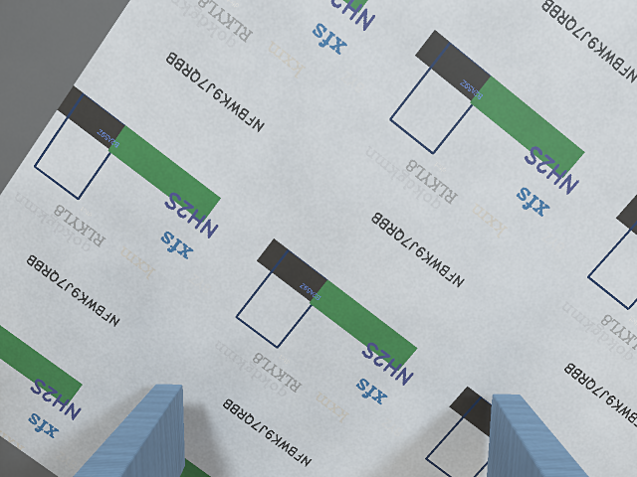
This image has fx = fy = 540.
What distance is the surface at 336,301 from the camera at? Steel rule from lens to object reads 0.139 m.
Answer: 0.139 m
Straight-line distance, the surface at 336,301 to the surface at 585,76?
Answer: Approx. 0.081 m
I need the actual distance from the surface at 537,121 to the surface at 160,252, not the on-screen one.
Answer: Approx. 0.099 m
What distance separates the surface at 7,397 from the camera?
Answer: Approx. 0.146 m
